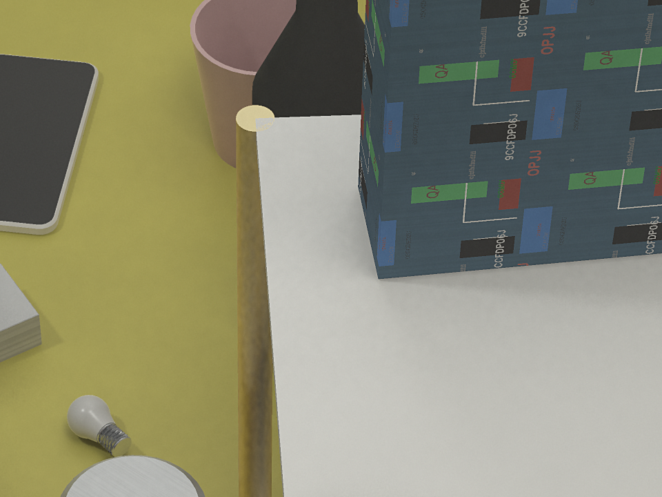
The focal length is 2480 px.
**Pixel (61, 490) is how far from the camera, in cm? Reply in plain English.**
Seen from the camera, pixel (61, 490) lies at a depth of 134.9 cm.

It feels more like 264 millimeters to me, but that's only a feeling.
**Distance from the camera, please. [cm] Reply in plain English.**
Seen from the camera, pixel (61, 490) lies at a depth of 134.9 cm.

